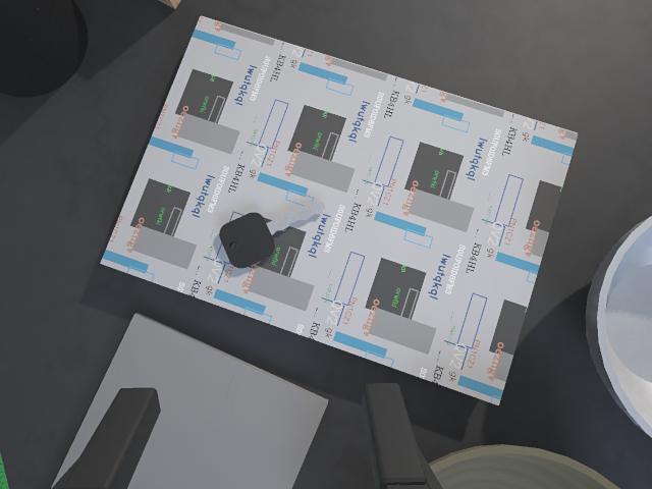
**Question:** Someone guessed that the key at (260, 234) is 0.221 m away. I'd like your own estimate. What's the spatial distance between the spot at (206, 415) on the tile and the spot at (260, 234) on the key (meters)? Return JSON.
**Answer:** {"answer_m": 0.09}

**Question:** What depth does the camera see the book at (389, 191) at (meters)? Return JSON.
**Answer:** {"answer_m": 0.193}

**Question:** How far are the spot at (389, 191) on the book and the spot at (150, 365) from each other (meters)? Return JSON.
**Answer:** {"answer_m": 0.143}

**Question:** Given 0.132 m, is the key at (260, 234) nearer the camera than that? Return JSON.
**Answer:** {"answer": false}

